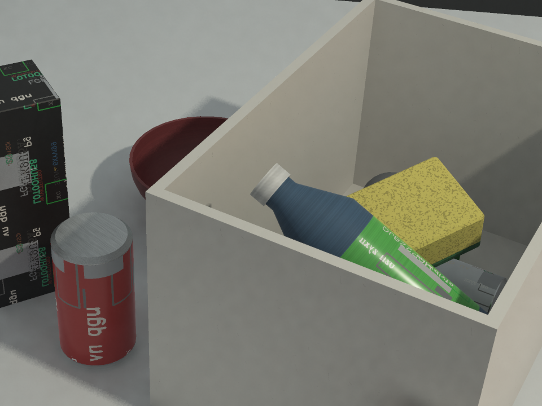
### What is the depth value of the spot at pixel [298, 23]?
The spot at pixel [298, 23] sits 1428 millimetres from the camera.

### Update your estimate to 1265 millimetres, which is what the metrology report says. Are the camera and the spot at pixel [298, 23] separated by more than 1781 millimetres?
no

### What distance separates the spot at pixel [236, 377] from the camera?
In camera coordinates, the spot at pixel [236, 377] has a depth of 712 millimetres.

